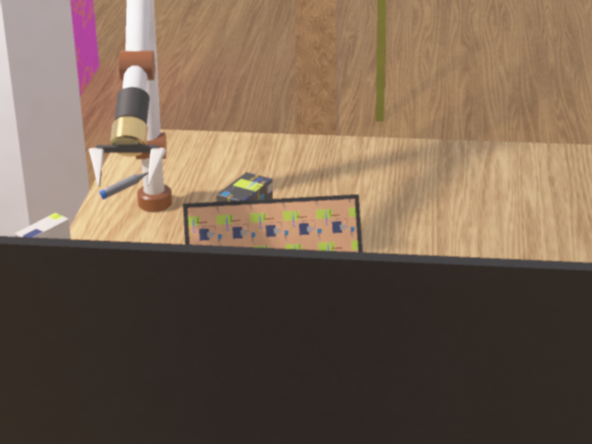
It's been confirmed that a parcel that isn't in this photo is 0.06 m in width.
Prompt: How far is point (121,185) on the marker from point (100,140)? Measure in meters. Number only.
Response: 2.8

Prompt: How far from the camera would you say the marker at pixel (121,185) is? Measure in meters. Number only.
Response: 2.27

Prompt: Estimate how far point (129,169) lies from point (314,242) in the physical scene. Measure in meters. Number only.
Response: 0.67

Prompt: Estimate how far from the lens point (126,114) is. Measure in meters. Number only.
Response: 2.32

